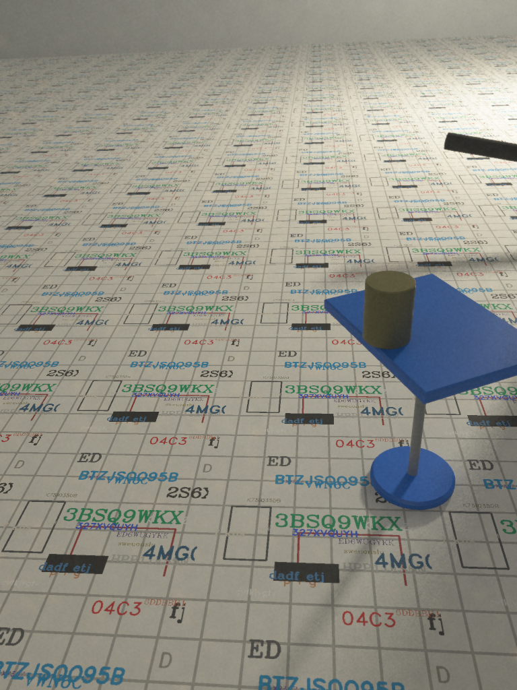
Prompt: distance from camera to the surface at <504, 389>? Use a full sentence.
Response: The scene depth at the surface at <504, 389> is 0.524 m.

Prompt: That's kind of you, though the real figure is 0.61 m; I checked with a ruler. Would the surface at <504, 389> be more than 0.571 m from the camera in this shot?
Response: Yes.

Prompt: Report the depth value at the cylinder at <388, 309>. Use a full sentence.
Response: Along the camera's viewing axis, the cylinder at <388, 309> is 0.387 m out.

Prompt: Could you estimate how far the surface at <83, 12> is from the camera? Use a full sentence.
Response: The camera sees the surface at <83, 12> at a depth of 3.218 m.

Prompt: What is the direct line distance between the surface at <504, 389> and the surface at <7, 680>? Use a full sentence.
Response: The segment joining the surface at <504, 389> and the surface at <7, 680> has a length of 0.498 m.

